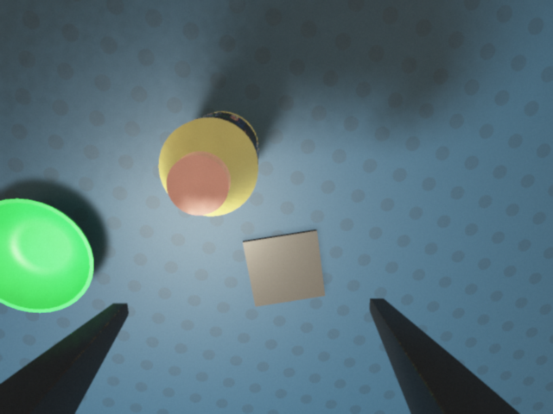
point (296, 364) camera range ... 14.6 in
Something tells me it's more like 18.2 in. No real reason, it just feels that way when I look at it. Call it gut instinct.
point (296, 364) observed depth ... 14.6 in
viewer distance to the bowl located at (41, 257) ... 12.5 in
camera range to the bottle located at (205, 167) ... 6.8 in
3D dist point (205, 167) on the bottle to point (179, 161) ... 0.5 in
